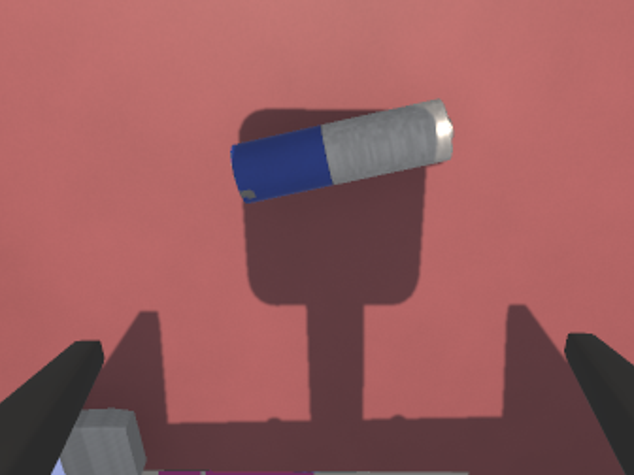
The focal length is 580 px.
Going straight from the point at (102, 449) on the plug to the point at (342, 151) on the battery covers 11.6 cm.
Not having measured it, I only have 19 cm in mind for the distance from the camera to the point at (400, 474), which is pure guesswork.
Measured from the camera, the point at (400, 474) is 19.1 cm away.
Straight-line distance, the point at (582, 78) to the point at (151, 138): 10.4 cm.
